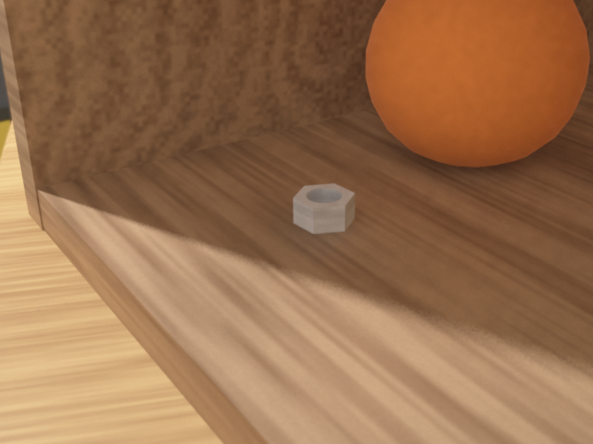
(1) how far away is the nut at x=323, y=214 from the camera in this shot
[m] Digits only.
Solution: 0.243
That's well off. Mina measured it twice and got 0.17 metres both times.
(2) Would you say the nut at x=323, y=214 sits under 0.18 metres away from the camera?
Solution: Yes
